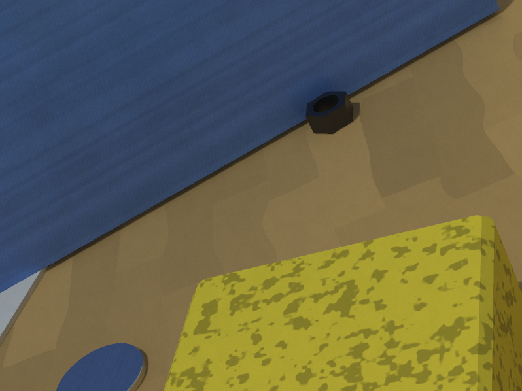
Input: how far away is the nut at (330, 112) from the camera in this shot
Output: 356 millimeters
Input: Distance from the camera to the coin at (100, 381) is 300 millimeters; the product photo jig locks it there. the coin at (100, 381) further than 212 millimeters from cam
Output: Yes
